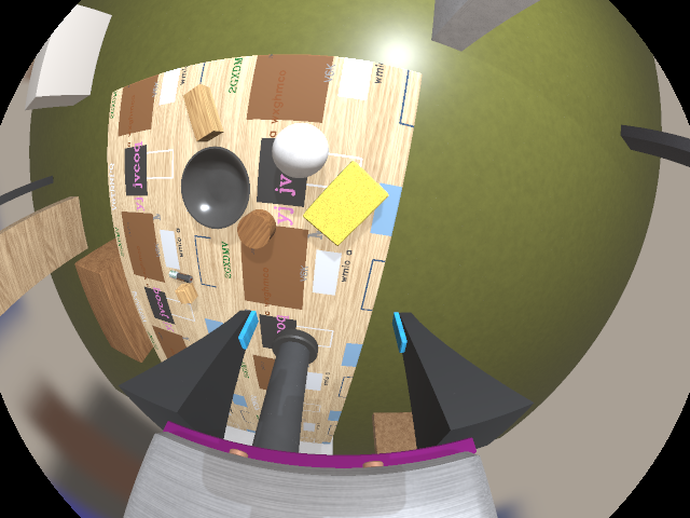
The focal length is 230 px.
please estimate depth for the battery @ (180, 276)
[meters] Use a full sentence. In camera coordinates, the battery @ (180, 276) has a depth of 0.344 m.
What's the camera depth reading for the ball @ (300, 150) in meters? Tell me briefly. The ball @ (300, 150) is at a depth of 0.217 m.
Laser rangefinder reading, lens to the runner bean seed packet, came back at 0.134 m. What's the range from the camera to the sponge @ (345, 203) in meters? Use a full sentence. The distance between the lens and the sponge @ (345, 203) is 0.277 m.
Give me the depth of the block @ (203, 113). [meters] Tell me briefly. The scene depth at the block @ (203, 113) is 0.22 m.
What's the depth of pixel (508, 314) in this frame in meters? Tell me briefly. The range from the camera to pixel (508, 314) is 1.55 m.
